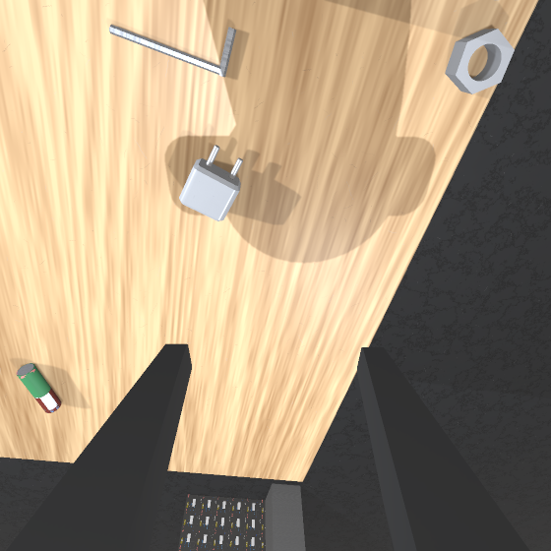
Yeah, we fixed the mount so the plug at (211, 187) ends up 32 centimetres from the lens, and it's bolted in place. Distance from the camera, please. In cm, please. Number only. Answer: 32
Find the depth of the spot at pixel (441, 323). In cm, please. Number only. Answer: 167.4
